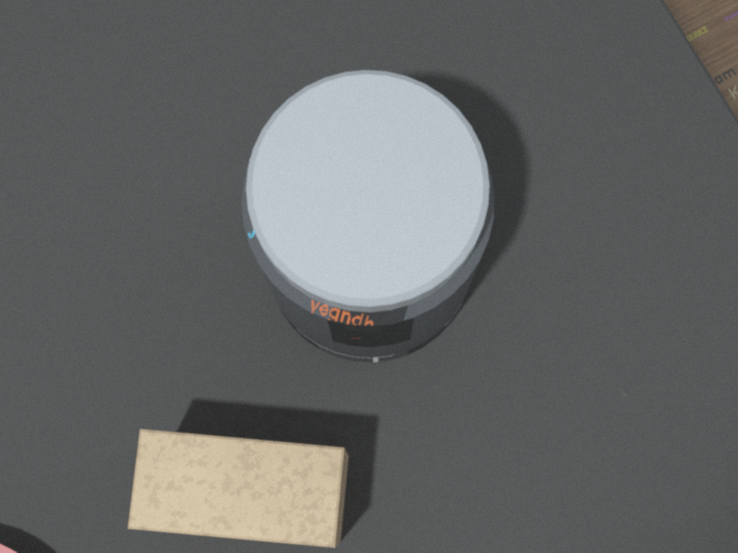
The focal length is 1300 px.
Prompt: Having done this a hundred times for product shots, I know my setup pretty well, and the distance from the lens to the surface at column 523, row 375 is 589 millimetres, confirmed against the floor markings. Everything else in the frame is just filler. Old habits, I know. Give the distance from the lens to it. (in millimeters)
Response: 589

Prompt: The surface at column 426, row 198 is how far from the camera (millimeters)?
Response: 449

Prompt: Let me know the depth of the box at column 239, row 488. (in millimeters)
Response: 499

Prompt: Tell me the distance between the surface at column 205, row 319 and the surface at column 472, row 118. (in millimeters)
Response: 156

